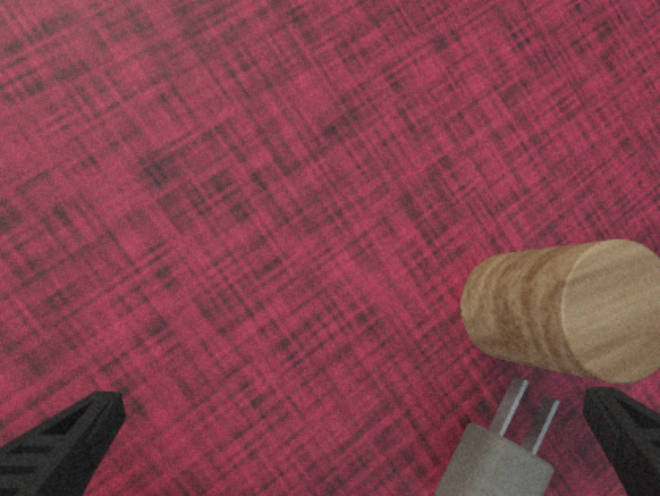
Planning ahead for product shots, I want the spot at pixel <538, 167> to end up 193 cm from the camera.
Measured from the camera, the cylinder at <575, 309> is 13 cm away.
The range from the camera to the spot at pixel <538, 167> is 20 cm.
